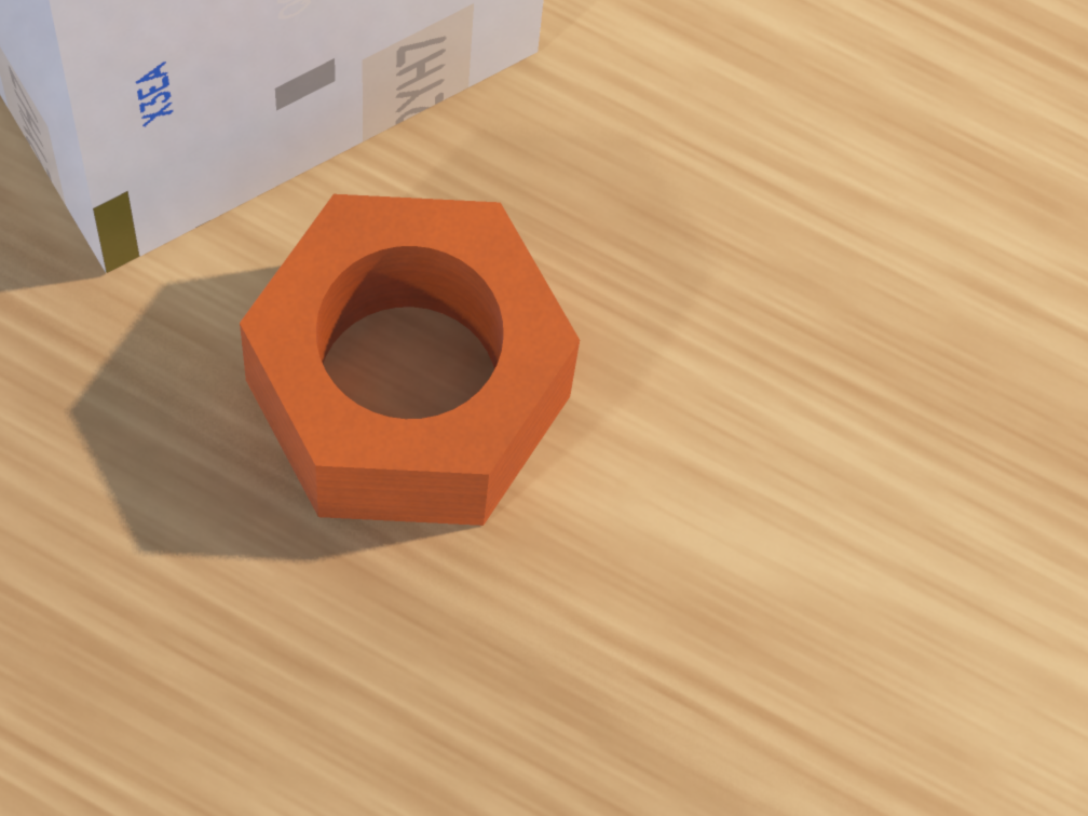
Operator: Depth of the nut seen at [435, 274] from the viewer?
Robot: about 391 mm
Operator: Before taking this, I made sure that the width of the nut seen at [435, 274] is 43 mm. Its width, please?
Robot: 43 mm
